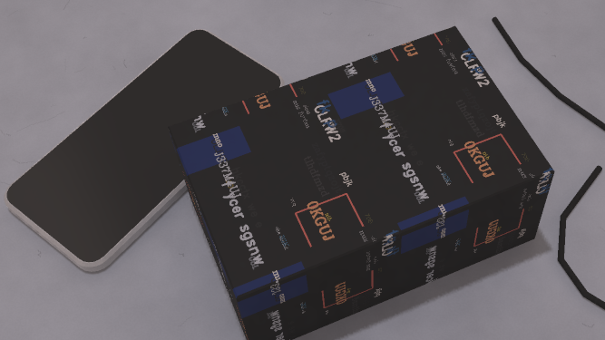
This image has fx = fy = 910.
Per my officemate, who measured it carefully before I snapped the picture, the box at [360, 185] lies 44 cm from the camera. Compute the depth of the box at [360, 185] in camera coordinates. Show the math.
Depth ~ 44.0 cm (your figure)
There's nothing to calculate: the depth is 44.0 cm.
